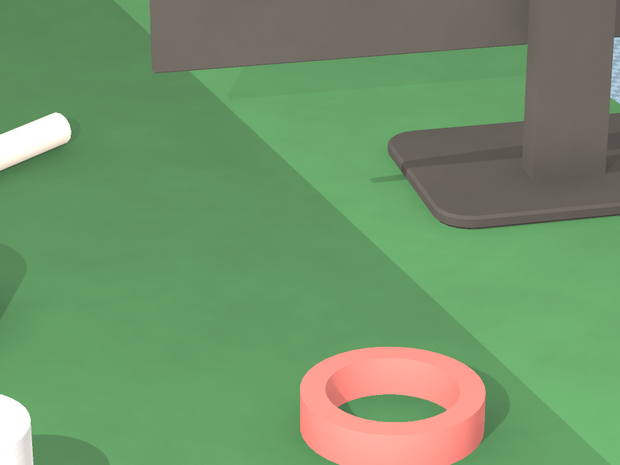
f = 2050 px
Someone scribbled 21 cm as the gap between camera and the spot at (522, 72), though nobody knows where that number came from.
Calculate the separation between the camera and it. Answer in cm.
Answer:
Approx. 171 cm.
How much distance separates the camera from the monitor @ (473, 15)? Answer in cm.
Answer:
Approx. 144 cm.
